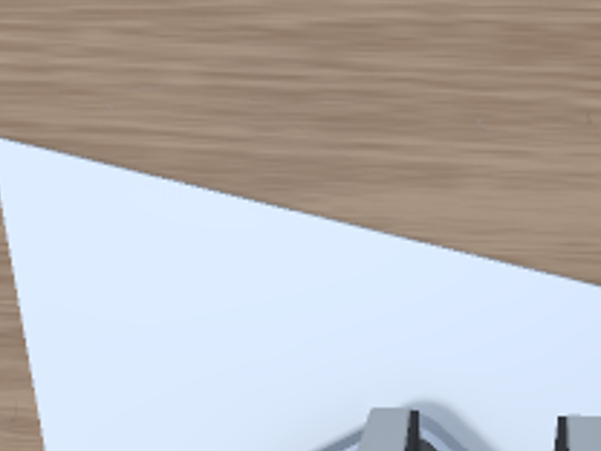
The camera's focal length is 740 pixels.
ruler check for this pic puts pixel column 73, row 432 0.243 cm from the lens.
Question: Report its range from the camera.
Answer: 0.243 cm can't be right. It looks like about 0.243 meters.

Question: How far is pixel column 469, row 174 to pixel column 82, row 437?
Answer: Somewhere around 0.153 meters.

